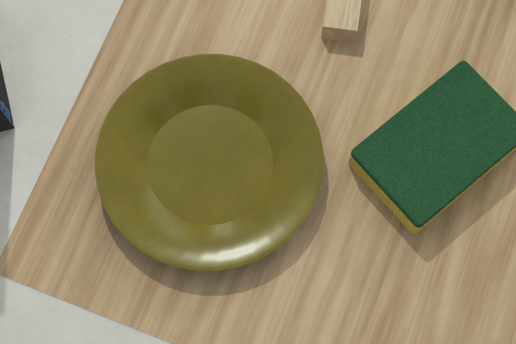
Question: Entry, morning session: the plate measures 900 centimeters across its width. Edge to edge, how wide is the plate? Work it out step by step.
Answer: 900 centimeters can't be right, so I'll go by the picture.
Distance from the camera ≈ 62.0 cm
Edge pixels: (94, 162), (323, 162)
Apparent span = 323 − 94 = 229 px
Focal length ≈ 900 px
Actual span = distance from the camera × apparent span ÷ focal length = 62.0 × 229 ÷ 900 = 15.8 cm
